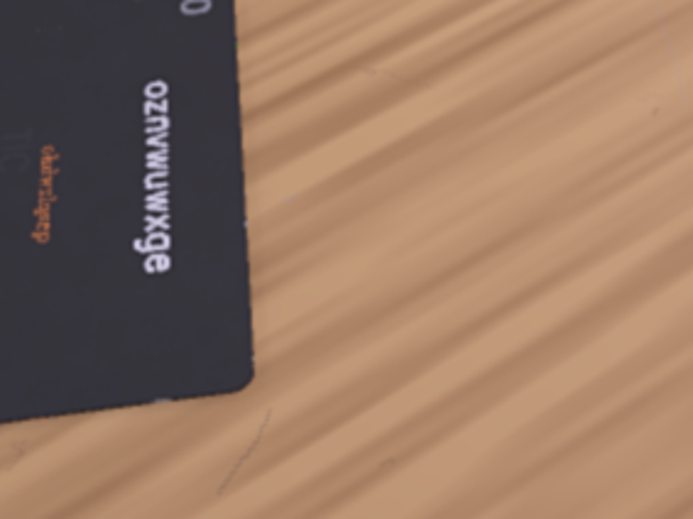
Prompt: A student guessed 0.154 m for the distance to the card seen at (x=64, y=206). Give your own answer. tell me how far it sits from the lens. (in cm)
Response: 20.9

